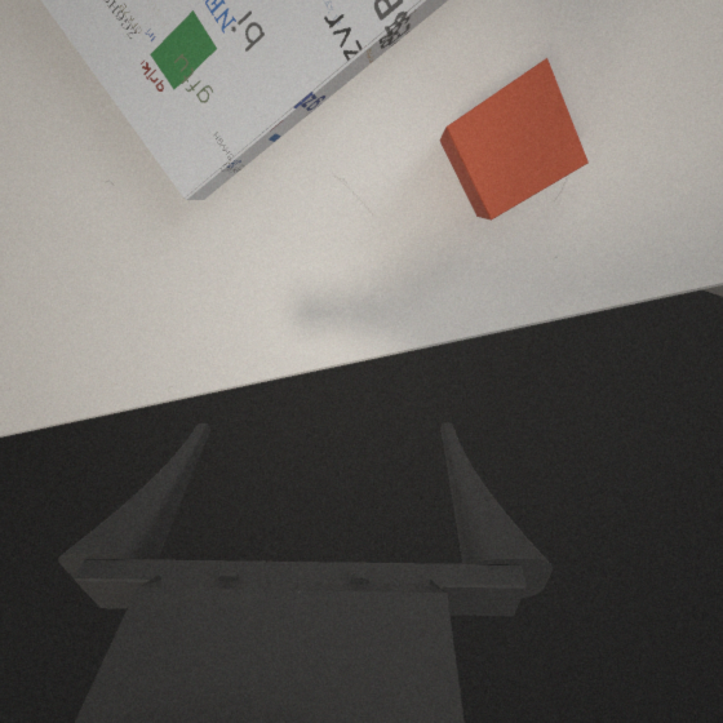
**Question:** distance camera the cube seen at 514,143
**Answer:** ~14.9 cm.

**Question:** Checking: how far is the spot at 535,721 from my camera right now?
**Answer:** ~137.2 cm.

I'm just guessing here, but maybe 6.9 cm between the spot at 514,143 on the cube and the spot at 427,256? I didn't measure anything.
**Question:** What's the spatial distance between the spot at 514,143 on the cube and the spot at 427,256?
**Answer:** ~6.6 cm.

